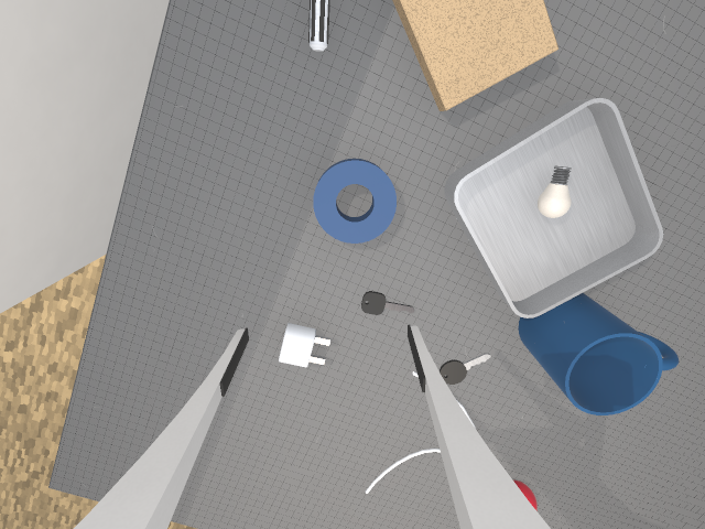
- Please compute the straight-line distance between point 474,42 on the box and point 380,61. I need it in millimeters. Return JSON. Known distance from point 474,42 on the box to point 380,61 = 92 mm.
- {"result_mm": 92}
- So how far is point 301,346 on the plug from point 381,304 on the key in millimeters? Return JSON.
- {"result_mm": 111}
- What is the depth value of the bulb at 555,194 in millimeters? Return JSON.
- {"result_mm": 429}
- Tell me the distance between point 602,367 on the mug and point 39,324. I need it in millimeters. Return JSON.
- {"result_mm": 2009}
